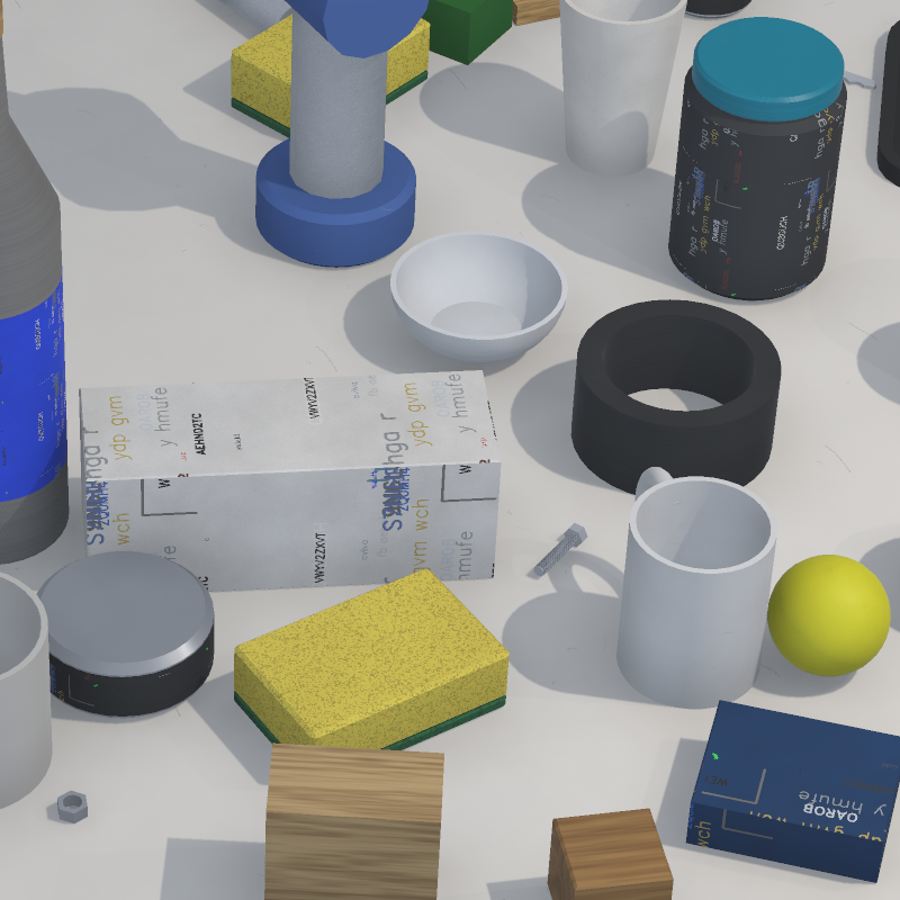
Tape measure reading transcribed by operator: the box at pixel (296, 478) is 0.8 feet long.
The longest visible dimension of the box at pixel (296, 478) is 0.8 feet.
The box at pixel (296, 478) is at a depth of 7.3 feet.
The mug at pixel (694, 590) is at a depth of 7.1 feet.
